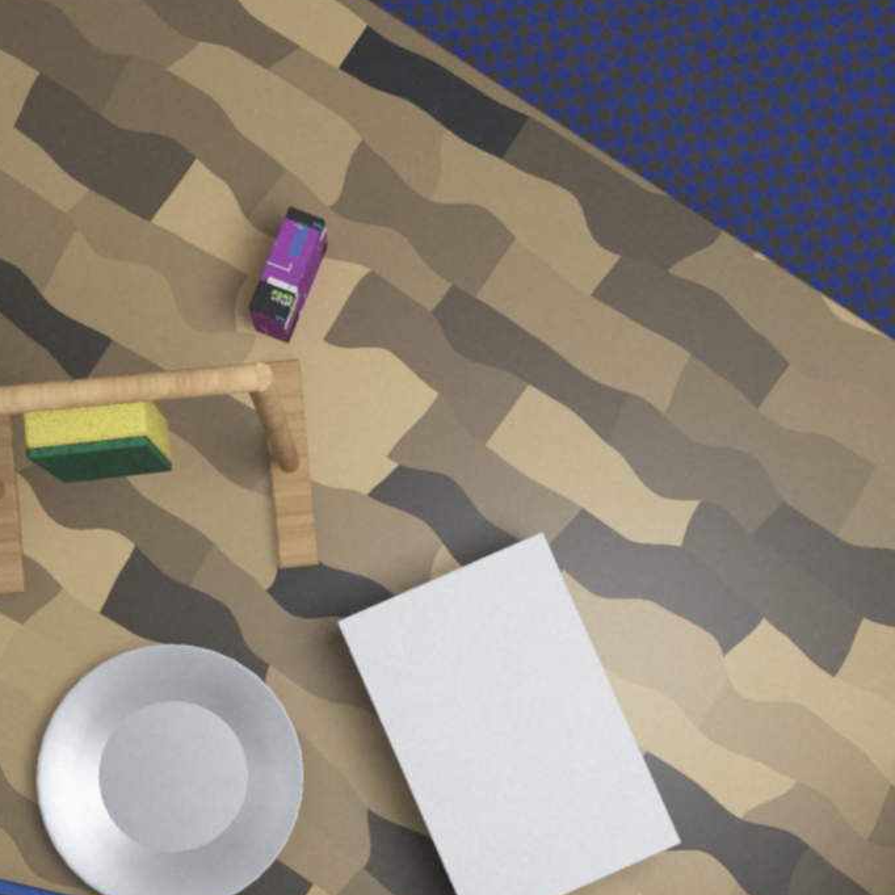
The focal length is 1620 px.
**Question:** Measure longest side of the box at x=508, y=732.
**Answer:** 24.1 cm

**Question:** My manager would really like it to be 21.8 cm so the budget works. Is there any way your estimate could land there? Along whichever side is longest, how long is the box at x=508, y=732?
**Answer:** 24.1 cm

